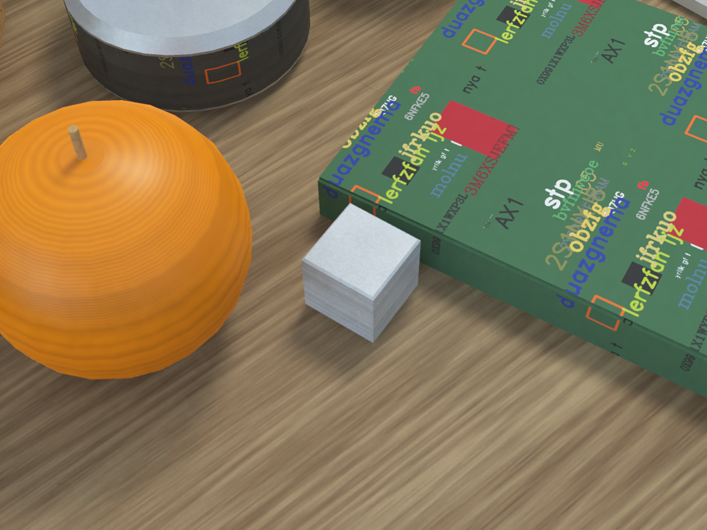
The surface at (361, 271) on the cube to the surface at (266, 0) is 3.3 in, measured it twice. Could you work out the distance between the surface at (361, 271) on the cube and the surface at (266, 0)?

3.3 in

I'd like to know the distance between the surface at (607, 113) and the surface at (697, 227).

1.6 in

